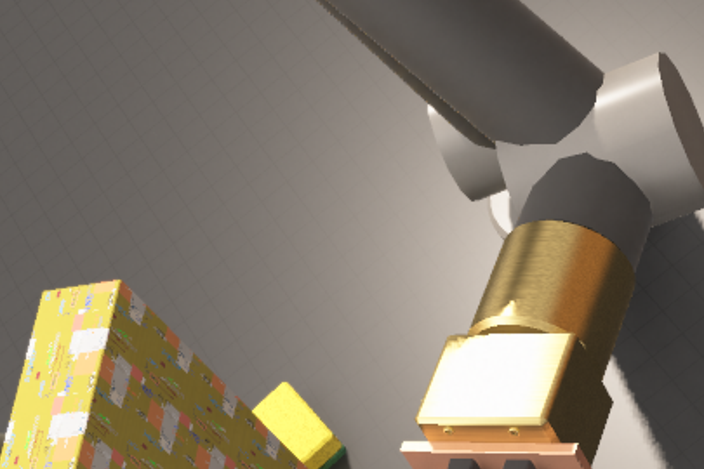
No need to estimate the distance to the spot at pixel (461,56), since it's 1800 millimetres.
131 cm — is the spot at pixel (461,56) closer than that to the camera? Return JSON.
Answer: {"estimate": false}
